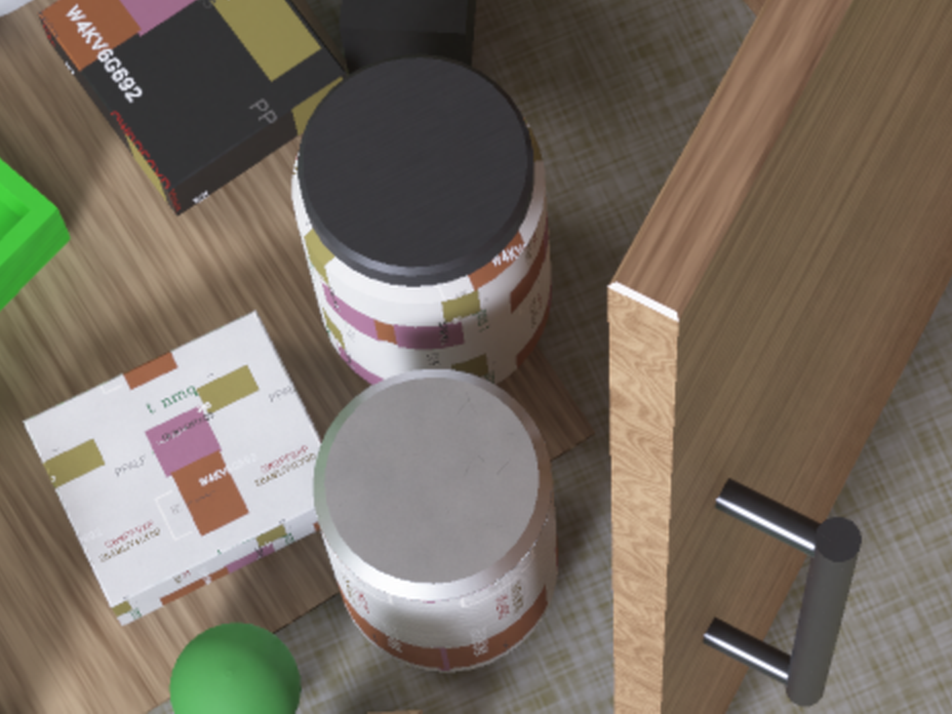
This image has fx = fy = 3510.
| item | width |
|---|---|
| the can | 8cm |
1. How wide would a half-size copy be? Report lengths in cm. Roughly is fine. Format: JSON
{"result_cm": 4}
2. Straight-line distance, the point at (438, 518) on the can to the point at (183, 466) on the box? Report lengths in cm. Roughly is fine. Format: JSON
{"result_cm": 14}
